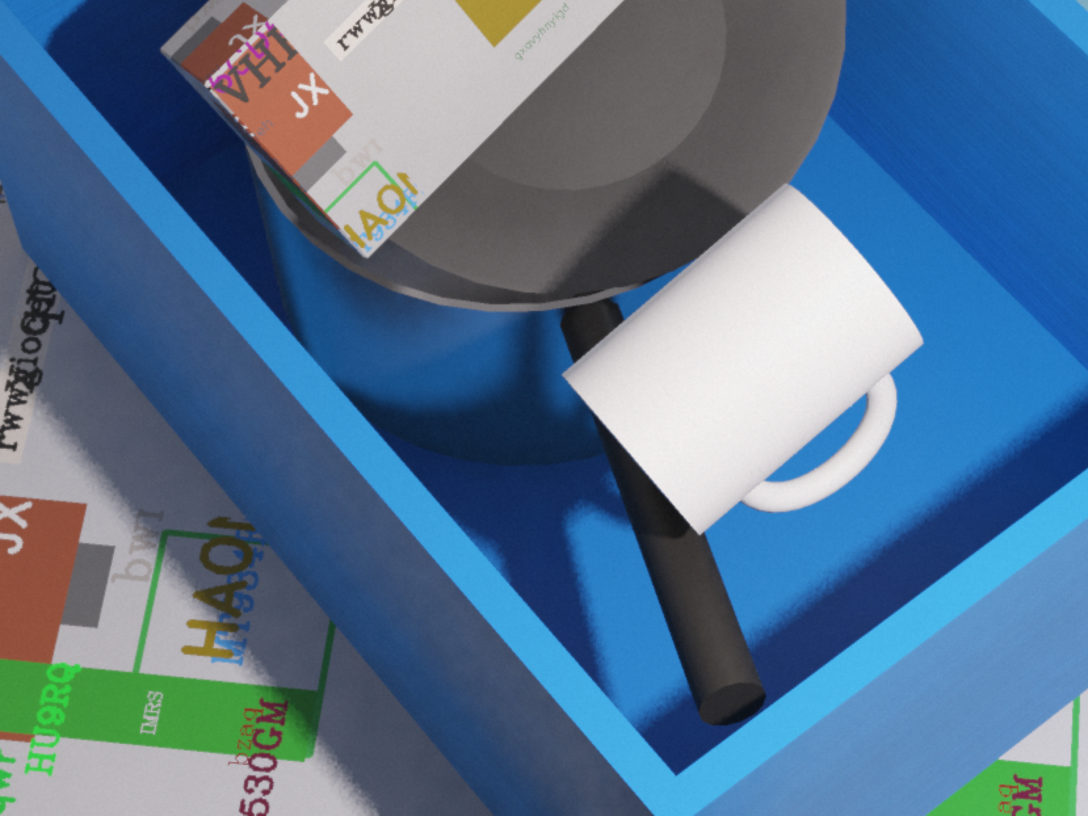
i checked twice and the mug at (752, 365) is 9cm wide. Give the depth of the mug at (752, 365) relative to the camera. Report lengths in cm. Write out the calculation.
True span = 9.0 cm (as stated)
Edge pixels: (649, 475), (879, 278)
Apparent span = √((879 − 649)² + (475 − 278)²) = 303 px
Focal length ≈ 3000 px
Depth = focal length × true span / apparent span = 3000 × 9.0 / 303 = 89.1 cm
